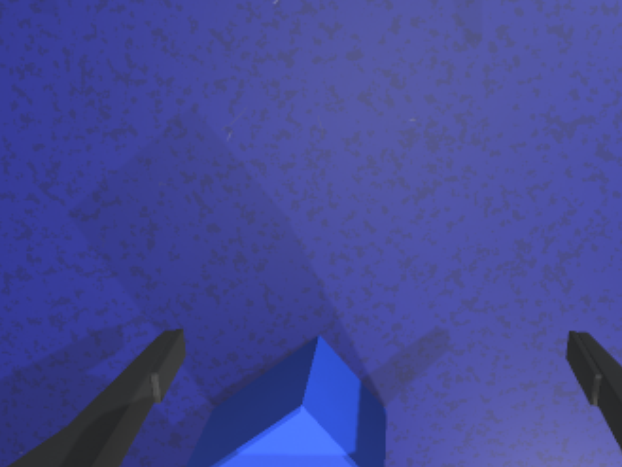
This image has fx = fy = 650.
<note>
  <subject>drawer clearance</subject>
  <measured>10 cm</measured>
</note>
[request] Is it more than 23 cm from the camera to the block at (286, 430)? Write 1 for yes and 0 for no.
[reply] 0
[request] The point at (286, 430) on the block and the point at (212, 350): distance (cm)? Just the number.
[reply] 5.2
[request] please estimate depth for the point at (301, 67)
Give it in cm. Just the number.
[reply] 18.3
